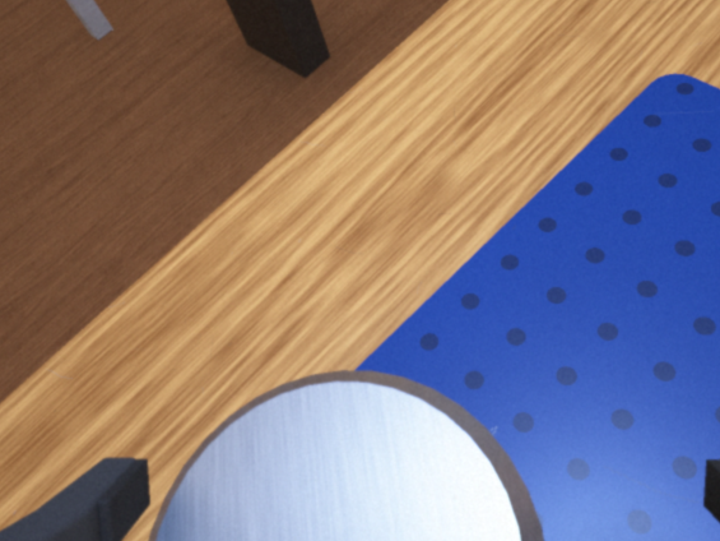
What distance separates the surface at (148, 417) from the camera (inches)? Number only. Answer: 10
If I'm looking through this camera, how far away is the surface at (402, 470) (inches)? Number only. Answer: 4
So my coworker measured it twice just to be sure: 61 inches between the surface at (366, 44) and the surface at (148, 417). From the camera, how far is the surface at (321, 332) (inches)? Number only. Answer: 9
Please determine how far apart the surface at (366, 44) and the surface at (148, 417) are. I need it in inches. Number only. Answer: 61
